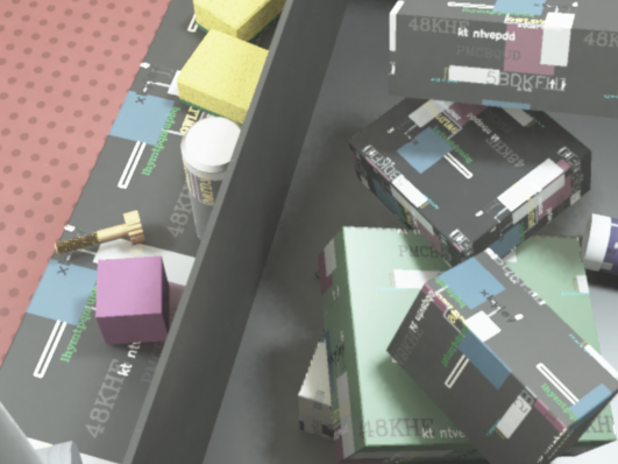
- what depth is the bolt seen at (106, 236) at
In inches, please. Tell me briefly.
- 37 in, roughly.
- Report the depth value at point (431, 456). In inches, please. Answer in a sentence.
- Its depth is about 30.3 in.
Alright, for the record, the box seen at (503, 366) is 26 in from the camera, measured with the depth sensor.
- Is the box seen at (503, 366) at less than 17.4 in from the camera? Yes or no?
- no
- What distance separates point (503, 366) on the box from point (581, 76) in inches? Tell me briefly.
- Straight line: 8 in.
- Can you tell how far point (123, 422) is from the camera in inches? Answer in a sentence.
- It's 34.8 in away.
